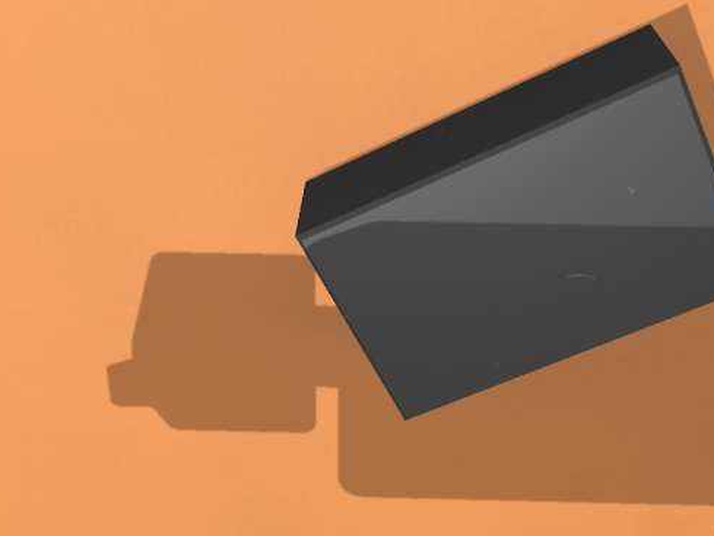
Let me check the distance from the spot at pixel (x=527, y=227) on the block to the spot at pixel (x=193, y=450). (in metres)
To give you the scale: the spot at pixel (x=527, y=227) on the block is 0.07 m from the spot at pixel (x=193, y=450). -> 0.07 m
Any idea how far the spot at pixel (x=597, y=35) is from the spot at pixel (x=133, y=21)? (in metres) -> 0.06 m
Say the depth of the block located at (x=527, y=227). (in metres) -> 0.13 m
